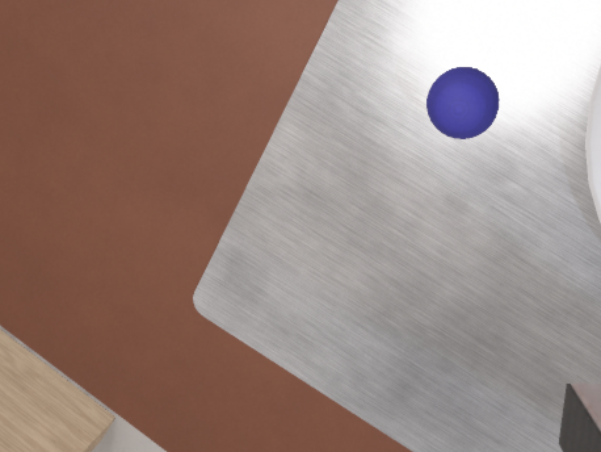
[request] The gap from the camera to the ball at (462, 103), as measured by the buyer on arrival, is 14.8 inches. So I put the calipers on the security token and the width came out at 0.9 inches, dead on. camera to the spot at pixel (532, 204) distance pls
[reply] 16.8 inches
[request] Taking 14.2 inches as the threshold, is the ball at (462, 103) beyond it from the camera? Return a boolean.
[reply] true
